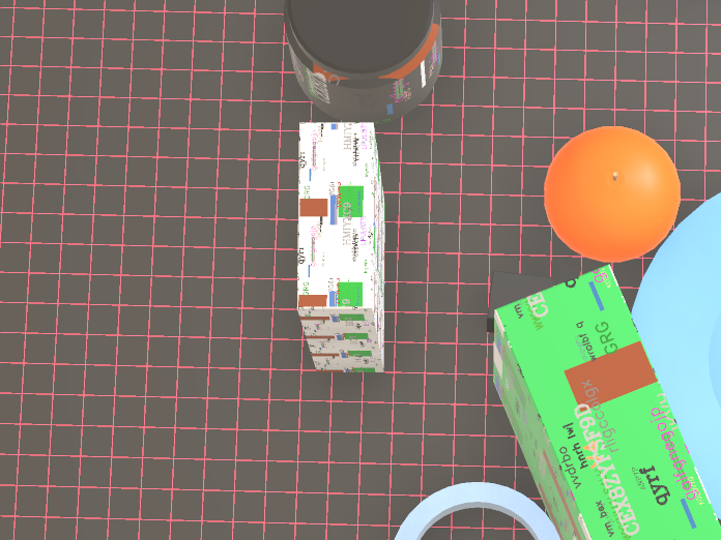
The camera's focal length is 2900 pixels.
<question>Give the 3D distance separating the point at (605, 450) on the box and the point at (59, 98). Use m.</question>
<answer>0.44m.</answer>
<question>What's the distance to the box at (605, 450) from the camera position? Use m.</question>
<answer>1.43m.</answer>
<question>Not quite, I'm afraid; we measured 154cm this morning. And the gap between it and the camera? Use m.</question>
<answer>1.54m.</answer>
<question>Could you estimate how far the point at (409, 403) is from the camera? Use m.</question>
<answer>1.77m.</answer>
